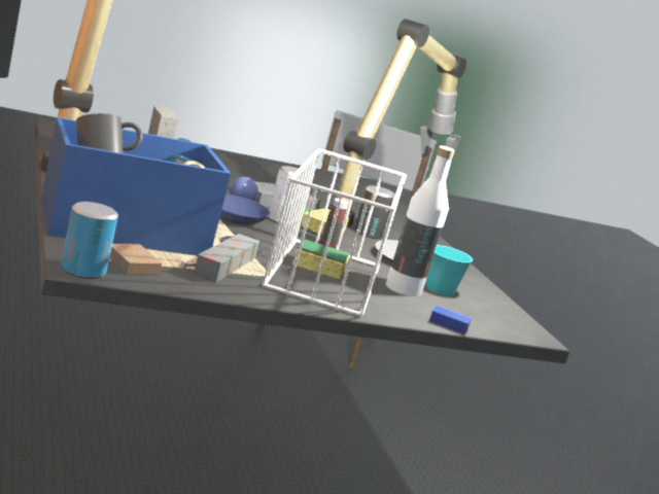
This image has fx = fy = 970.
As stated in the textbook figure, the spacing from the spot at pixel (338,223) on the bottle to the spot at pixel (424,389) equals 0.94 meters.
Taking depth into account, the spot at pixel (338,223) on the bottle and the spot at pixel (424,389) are 0.94 meters apart.
